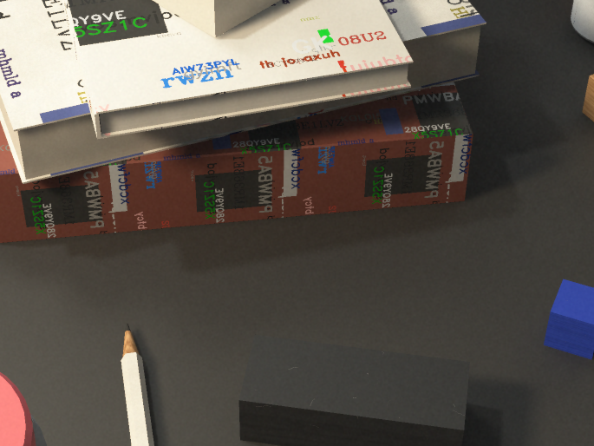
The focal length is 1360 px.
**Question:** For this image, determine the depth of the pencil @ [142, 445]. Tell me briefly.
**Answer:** Roughly 595 mm from the viewpoint.

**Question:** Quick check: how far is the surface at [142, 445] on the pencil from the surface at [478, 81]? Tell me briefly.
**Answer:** roughly 326 mm

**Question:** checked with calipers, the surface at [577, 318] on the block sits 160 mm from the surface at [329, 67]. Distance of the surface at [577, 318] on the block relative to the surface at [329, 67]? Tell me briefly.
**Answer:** Straight line: 160 mm.

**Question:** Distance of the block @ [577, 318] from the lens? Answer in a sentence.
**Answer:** The depth is 616 mm.

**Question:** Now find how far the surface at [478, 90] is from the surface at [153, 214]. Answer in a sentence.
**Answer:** I get 210 mm.

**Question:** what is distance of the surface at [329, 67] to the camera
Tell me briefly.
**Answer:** 631 mm from the camera.

